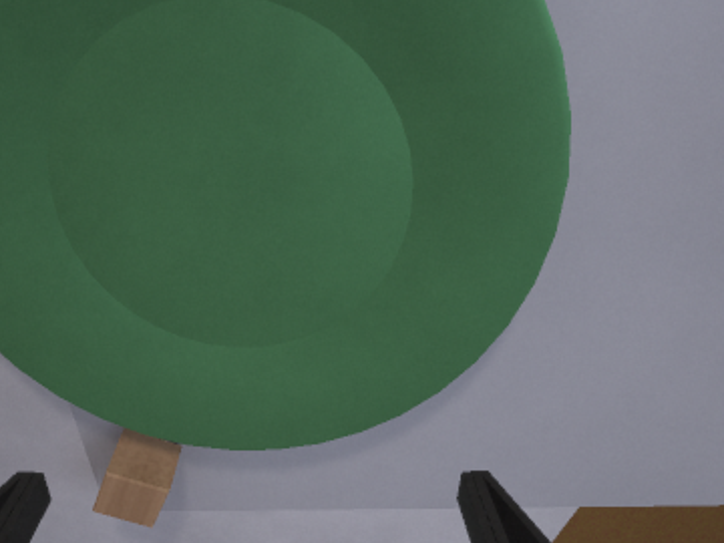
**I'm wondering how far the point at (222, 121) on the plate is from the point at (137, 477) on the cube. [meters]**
0.162 m

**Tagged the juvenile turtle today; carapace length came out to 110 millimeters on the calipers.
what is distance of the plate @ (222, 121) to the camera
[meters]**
0.19 m

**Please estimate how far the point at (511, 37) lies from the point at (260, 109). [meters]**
0.081 m

